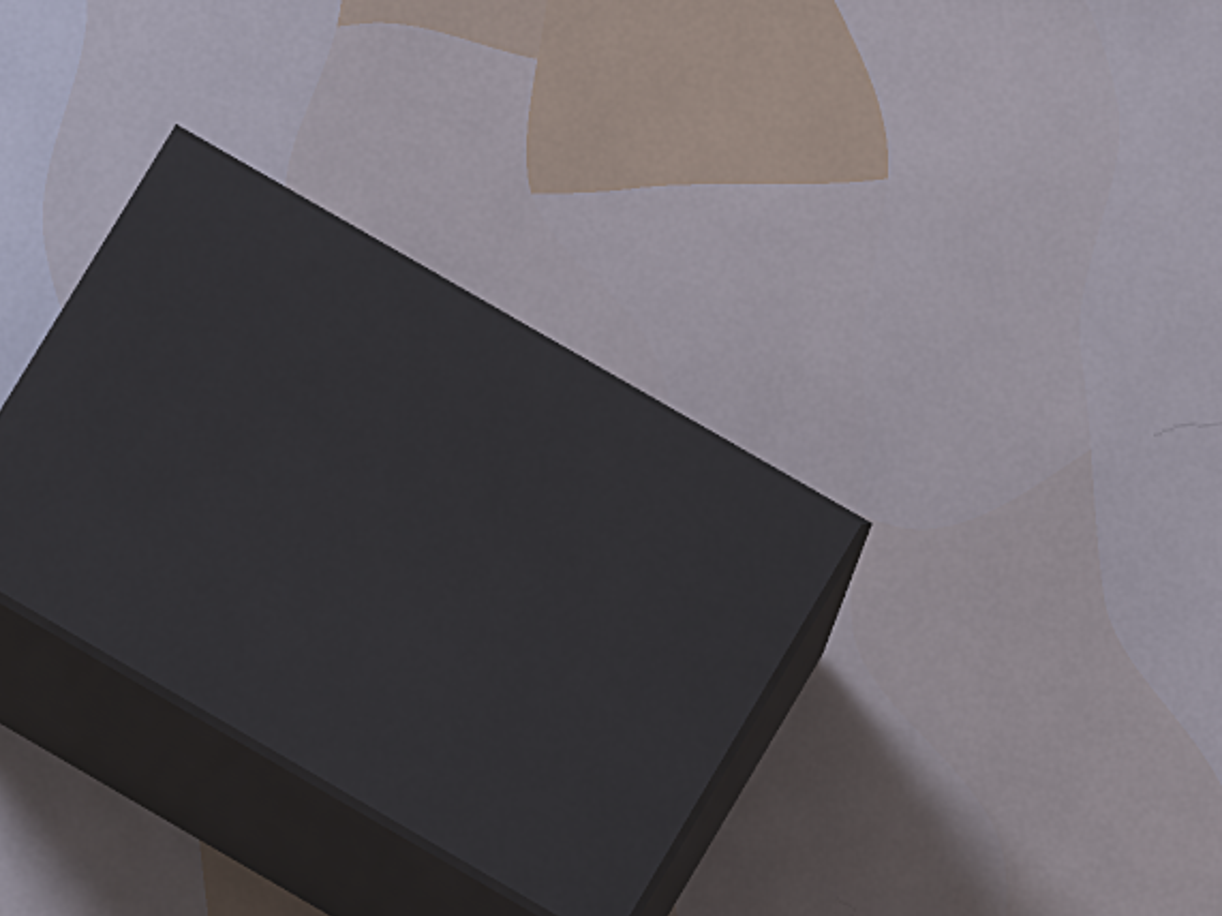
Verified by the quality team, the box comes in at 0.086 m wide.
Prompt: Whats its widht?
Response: 0.086 m

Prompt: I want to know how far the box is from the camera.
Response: 0.841 m

